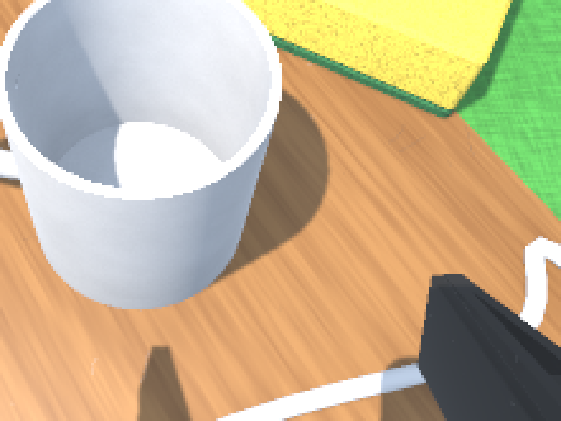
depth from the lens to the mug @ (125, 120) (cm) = 28.7
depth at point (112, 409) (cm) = 24.5
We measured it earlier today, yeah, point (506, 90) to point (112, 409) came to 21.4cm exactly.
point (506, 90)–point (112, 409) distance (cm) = 21.4
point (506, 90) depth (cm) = 33.4
